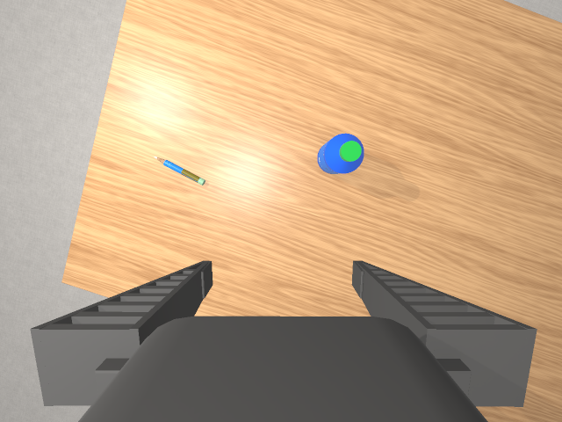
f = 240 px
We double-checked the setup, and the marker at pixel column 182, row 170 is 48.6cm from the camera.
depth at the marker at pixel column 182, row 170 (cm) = 48.6
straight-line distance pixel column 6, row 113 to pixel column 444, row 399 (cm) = 199.9
